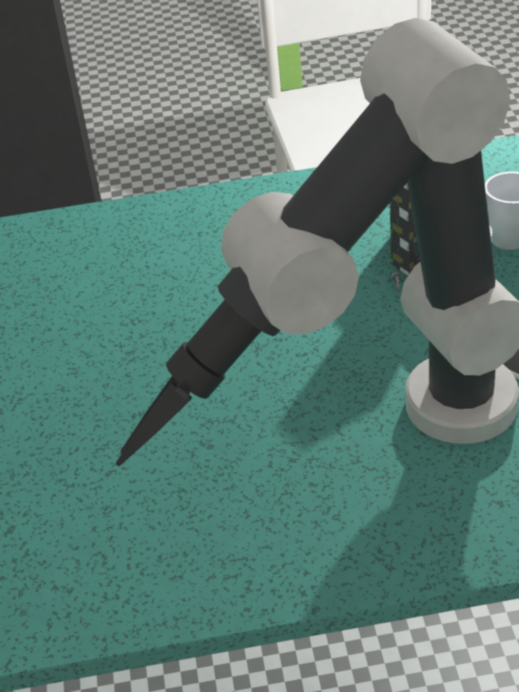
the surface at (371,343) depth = 1.7m
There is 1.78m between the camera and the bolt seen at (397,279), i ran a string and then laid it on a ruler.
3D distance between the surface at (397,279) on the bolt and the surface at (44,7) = 1.12m
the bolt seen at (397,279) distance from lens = 1.78m
